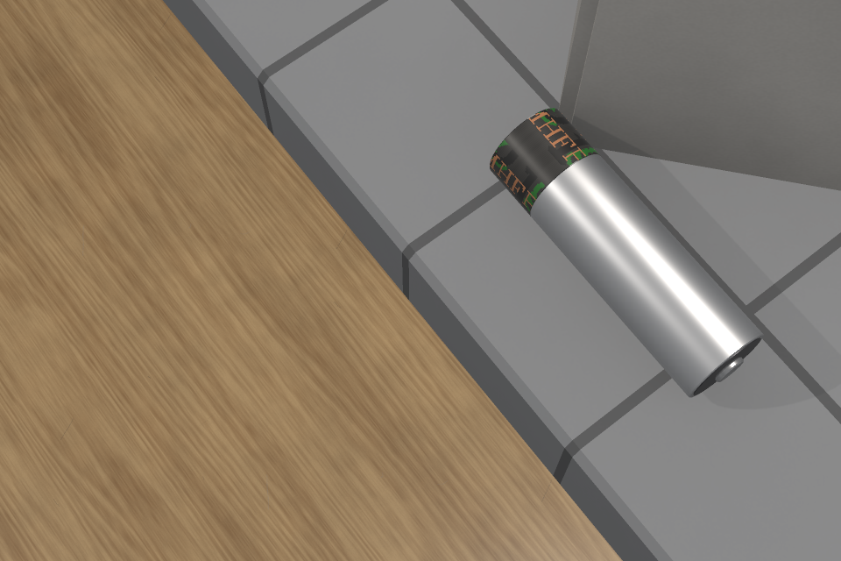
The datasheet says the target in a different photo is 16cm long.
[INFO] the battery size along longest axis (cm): 7
